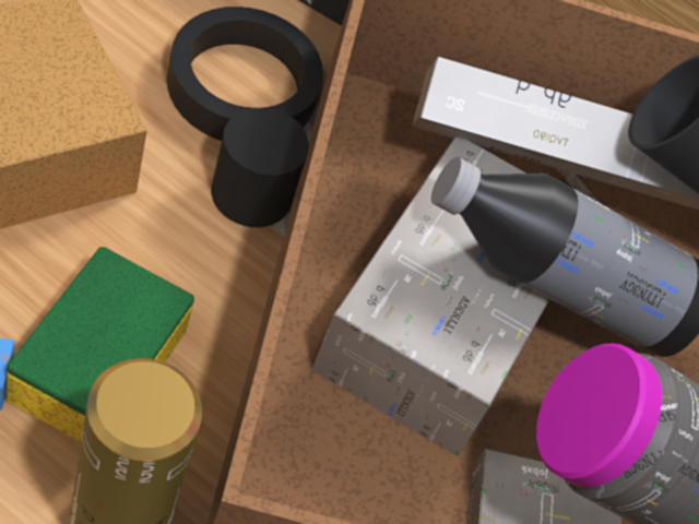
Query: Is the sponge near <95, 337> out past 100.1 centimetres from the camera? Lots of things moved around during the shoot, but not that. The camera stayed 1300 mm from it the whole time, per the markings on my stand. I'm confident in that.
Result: Yes
